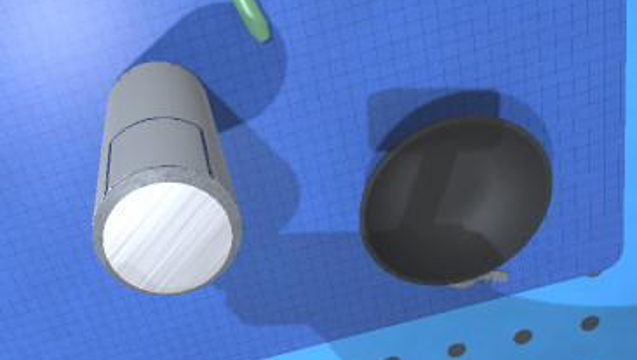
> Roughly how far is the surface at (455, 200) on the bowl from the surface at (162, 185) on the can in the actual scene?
About 9 inches, straight-line.
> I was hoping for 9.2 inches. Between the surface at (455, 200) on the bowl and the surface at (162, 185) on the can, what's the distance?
Roughly 9 inches in a straight line.
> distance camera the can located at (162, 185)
Estimated at 8.5 inches.
